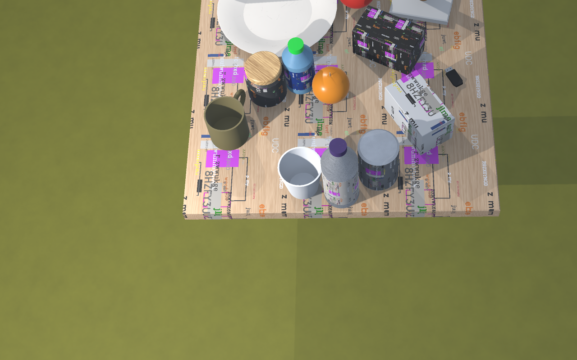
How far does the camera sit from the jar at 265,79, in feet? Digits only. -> 5.5
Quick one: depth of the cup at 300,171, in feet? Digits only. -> 5.5
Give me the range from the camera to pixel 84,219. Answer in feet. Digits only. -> 8.2
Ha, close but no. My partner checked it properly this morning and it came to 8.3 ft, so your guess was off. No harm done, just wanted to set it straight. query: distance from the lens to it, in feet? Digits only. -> 8.3
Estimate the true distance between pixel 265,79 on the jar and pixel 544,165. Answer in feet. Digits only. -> 3.6
